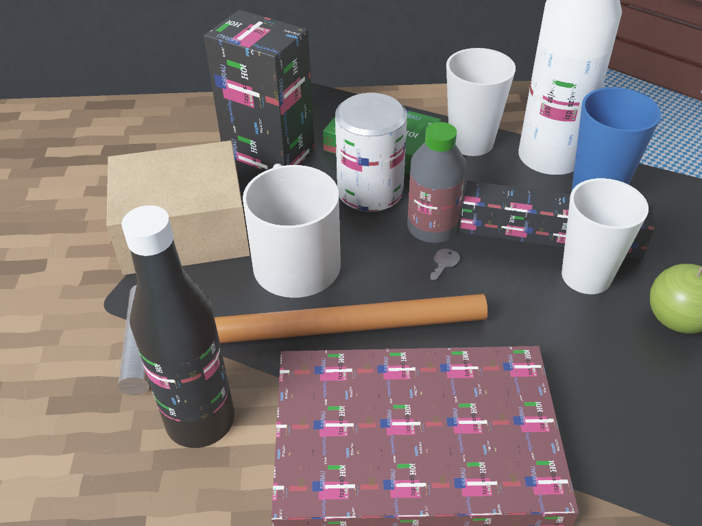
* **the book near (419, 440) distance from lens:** 24.2 inches
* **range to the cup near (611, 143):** 30.1 inches
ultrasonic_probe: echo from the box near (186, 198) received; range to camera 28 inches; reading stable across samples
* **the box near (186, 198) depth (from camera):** 28 inches
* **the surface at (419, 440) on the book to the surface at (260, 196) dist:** 10.7 inches
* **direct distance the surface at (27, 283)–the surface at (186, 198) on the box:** 6.9 inches
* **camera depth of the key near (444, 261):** 29.1 inches
